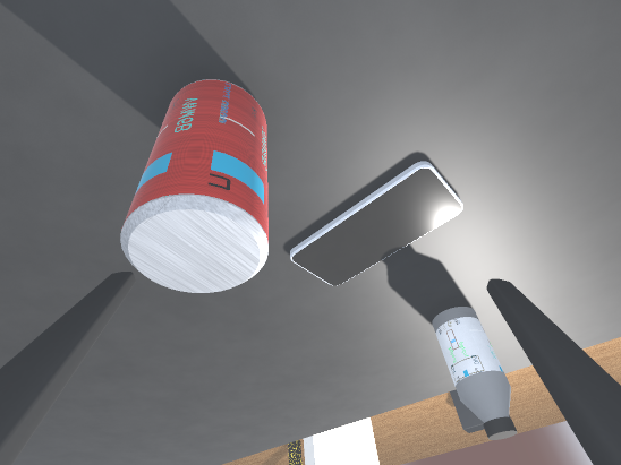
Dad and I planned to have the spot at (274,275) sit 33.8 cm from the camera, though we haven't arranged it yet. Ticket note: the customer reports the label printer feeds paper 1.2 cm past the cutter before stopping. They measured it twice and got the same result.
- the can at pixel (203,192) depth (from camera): 15.3 cm
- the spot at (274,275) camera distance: 38.2 cm
